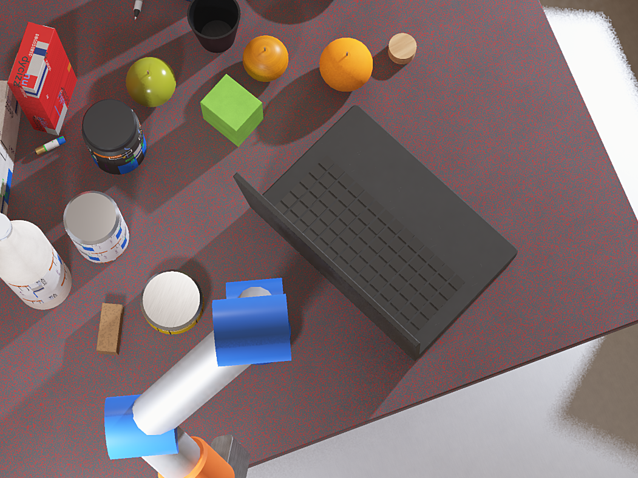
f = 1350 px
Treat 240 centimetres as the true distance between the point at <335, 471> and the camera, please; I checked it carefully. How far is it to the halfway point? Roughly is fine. 120 centimetres
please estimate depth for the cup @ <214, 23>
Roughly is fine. Approx. 182 centimetres
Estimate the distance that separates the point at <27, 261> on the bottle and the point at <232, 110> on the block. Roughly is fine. Approx. 35 centimetres
